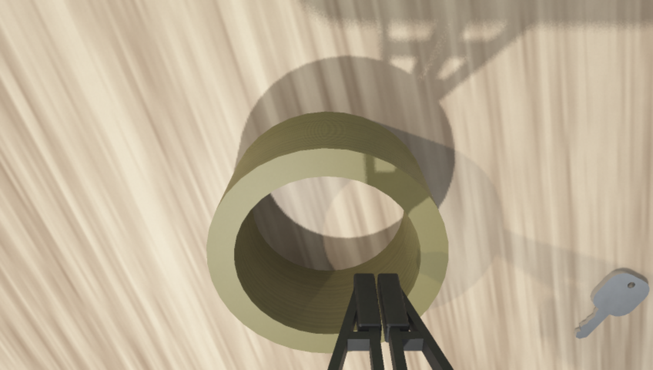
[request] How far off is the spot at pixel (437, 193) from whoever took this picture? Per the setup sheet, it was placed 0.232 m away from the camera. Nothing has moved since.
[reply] 0.232 m
